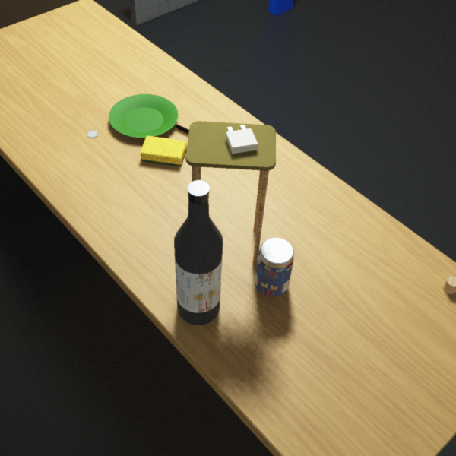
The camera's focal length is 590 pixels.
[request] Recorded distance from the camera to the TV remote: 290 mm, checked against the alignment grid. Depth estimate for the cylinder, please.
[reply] around 1064 mm
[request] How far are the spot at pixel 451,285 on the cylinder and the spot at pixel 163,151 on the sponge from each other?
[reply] around 640 mm
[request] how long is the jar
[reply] around 109 mm
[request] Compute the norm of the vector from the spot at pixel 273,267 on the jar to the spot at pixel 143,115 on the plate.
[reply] around 580 mm
